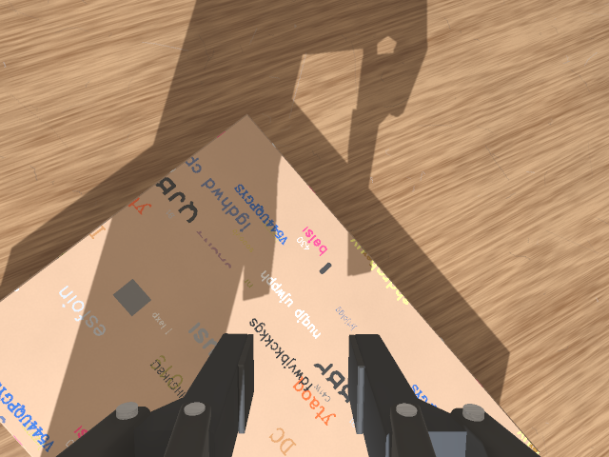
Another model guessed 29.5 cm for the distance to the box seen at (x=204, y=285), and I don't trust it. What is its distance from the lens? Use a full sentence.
The camera sees the box seen at (x=204, y=285) at a depth of 17.5 cm.
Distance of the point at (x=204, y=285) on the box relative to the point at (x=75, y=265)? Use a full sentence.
Taking depth into account, the point at (x=204, y=285) on the box and the point at (x=75, y=265) are 5.1 cm apart.
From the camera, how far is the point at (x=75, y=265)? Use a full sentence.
Along the camera's viewing axis, the point at (x=75, y=265) is 16.6 cm out.
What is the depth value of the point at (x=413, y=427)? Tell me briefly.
The point at (x=413, y=427) sits 8.6 cm from the camera.
